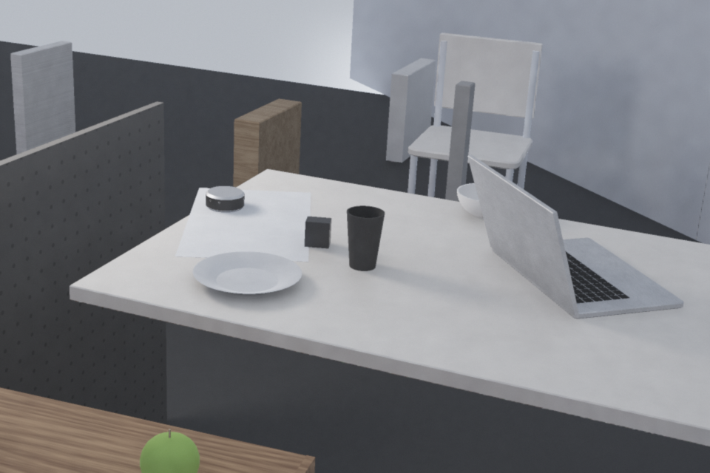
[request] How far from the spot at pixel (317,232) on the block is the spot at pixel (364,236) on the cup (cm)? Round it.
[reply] roughly 15 cm
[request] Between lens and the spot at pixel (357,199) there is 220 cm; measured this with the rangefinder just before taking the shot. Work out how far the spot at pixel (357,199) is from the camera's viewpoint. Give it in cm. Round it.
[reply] Depth: 220 cm.
